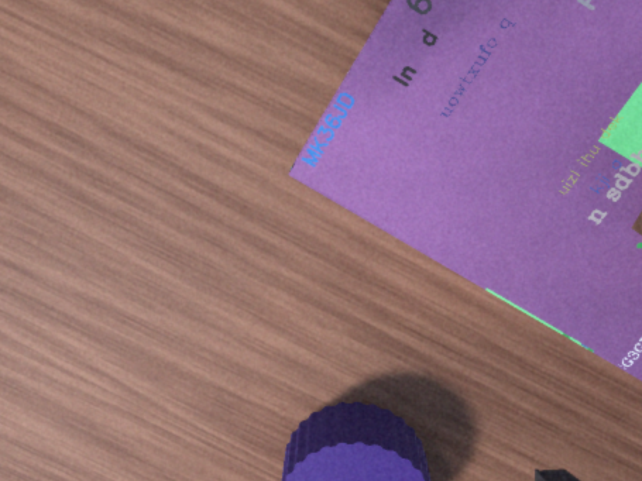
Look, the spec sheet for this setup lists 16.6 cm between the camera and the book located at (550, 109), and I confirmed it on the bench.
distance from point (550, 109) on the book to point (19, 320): 16.5 cm
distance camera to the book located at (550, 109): 16.6 cm
